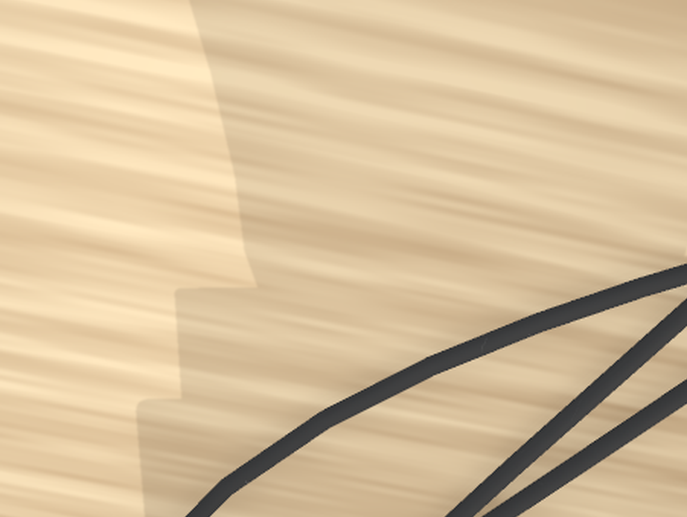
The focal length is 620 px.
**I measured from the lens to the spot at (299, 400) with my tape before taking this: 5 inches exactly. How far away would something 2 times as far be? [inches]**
10 inches

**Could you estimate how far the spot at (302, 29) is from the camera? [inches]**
Approximately 4.5 inches

